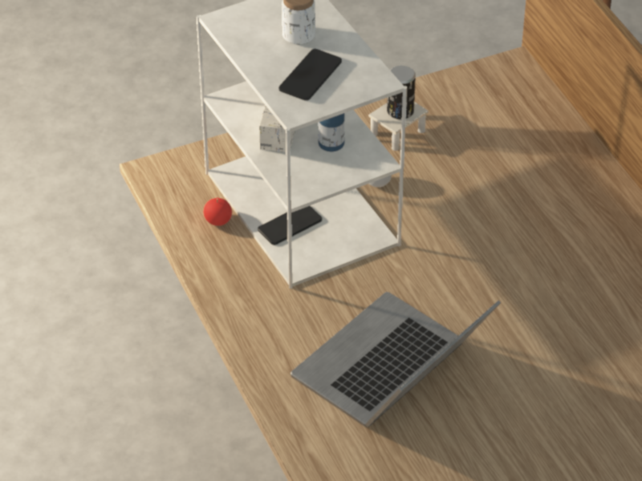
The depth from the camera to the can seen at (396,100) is 4.66 meters.
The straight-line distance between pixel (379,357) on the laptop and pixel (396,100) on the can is 0.73 meters.
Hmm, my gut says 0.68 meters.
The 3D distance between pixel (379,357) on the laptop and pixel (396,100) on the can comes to 0.73 meters.
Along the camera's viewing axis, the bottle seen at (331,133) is 4.32 meters out.
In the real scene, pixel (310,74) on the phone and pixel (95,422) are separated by 1.51 meters, point to point.
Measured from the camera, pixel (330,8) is 4.35 meters away.
